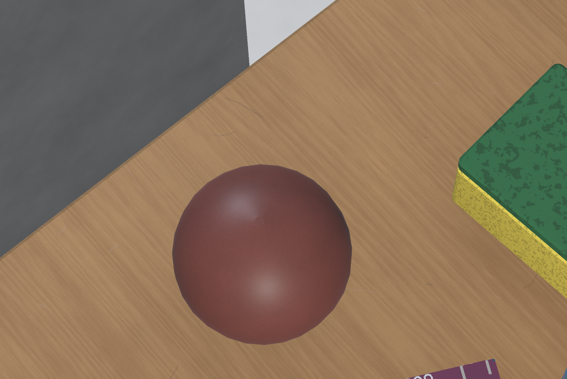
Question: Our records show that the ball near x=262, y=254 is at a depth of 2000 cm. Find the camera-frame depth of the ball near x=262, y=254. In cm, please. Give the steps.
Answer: 2000 cm can't be right, so I'll go by the picture.
Actual size ≈ 6.5 cm
Edges: (198, 317), (325, 190)
Size in pixels = √((325 - 198)² + (317 - 190)²) = 180 px
Focal length ≈ 1680 px
Distance = focal length · actual size / size in pixels = 1680 · 6.5 / 180 = 60.7 cm
